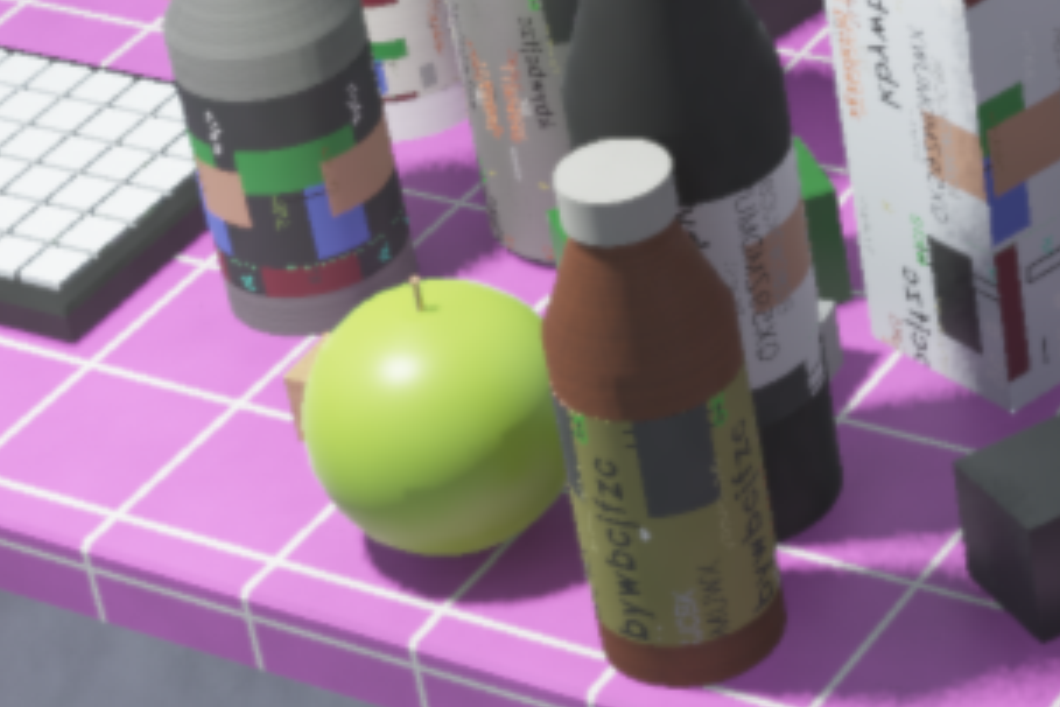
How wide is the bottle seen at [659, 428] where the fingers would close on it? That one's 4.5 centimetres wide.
4.5 centimetres
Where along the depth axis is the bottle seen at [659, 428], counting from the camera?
90.9 centimetres
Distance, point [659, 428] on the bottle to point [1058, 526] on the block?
10 centimetres
